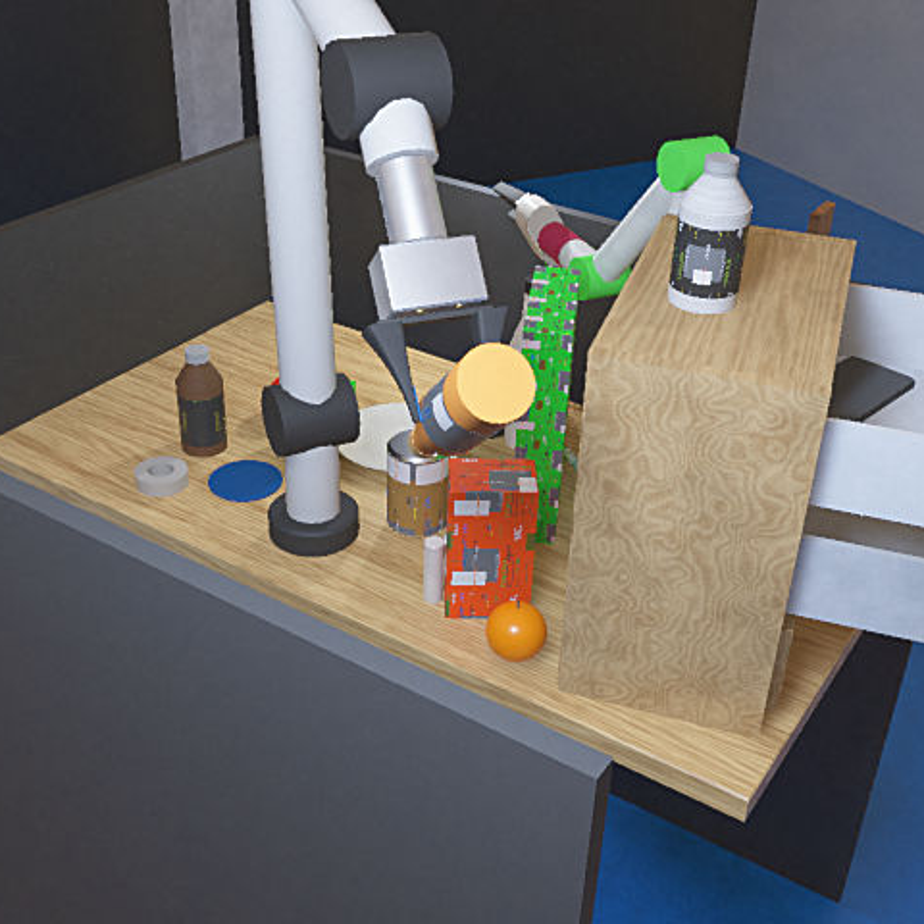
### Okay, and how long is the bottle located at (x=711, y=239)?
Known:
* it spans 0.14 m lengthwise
0.14 m.

